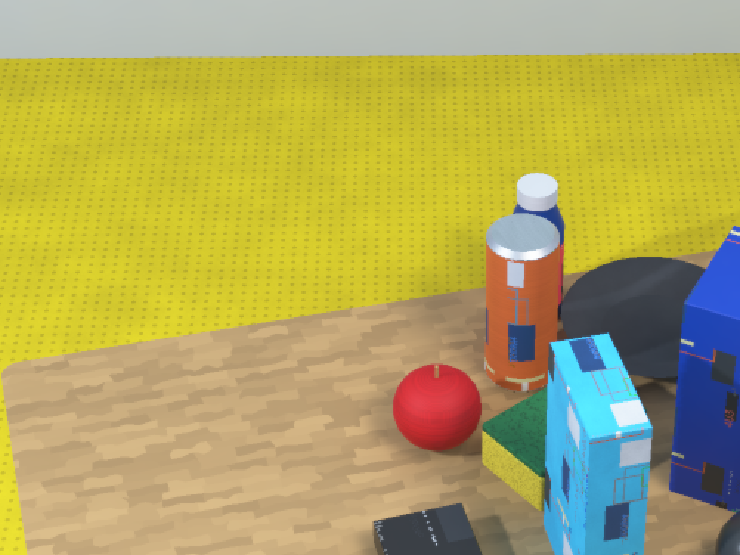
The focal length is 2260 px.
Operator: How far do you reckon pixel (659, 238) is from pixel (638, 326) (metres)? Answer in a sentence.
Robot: I get 0.1 m.
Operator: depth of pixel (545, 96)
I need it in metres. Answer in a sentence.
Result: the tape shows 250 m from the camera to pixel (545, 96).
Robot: That 250 m doesn't fit this picture. I'd estimate 2 m.
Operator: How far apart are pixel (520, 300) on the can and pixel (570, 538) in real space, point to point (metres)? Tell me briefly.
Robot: Just about 0.2 m.
